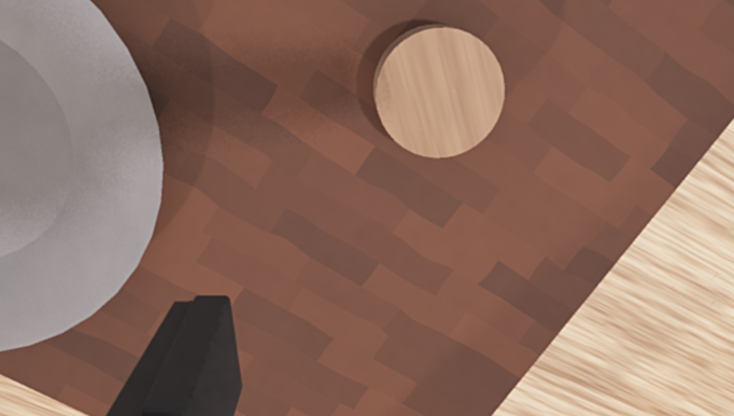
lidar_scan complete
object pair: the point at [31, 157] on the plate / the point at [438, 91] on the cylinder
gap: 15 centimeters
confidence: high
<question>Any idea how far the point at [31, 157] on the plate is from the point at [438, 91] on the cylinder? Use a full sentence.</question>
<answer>Taking depth into account, the point at [31, 157] on the plate and the point at [438, 91] on the cylinder are 15 centimeters apart.</answer>
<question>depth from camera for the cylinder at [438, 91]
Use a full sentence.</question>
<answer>The distance from the camera to the cylinder at [438, 91] is 24.3 centimeters.</answer>
